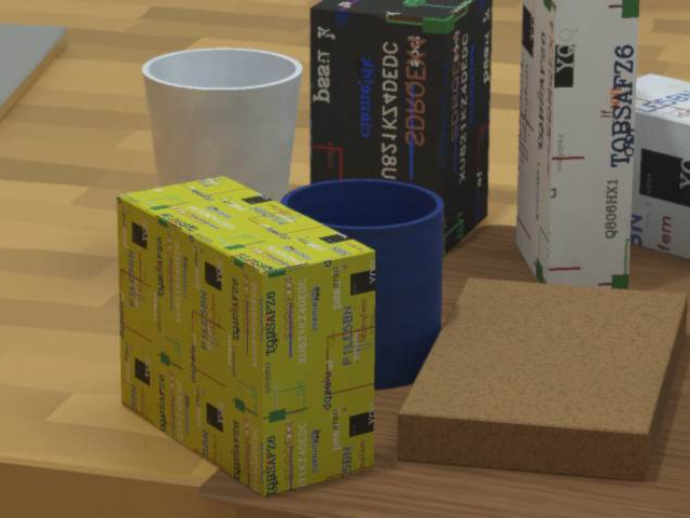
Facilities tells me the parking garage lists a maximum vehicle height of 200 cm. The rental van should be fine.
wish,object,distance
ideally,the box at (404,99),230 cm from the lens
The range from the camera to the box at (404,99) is 142.9 cm.
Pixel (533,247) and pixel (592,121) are 8.9 cm apart.
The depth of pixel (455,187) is 145.5 cm.
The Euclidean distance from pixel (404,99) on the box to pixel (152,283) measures 26.3 cm.
